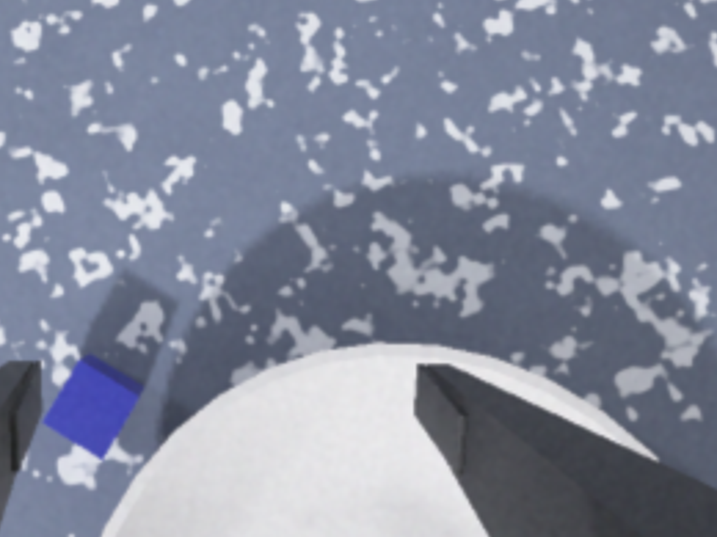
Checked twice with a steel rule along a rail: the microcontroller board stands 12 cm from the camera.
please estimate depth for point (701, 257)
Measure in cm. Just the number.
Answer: 24
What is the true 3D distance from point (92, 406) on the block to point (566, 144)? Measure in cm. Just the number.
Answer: 16
